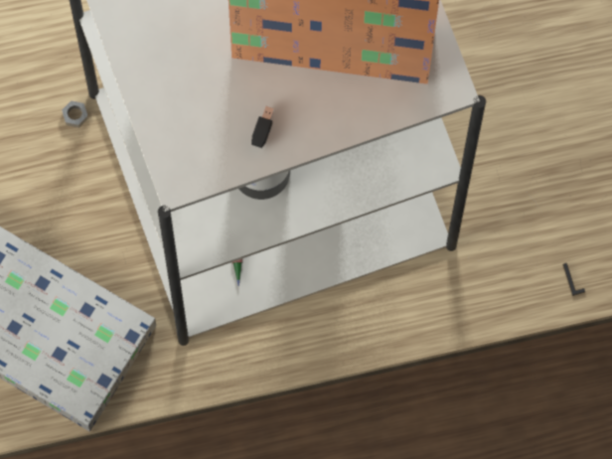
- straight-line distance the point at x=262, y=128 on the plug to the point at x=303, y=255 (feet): 2
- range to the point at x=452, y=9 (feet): 12.9
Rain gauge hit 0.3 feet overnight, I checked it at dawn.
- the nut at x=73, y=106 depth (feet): 12.8
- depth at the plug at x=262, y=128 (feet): 10.7
